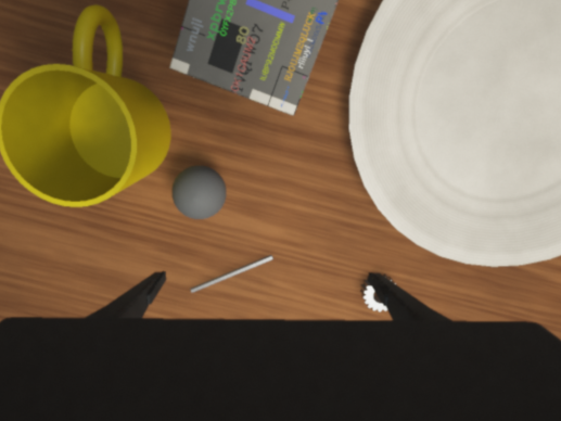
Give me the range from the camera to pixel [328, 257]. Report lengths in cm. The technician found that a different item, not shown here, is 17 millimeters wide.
Its depth is about 30.2 cm.

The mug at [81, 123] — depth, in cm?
That's 25.8 cm.

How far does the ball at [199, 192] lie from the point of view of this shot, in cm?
I'd estimate 24.1 cm.

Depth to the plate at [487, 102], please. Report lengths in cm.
The camera is 27 cm from the plate at [487, 102].

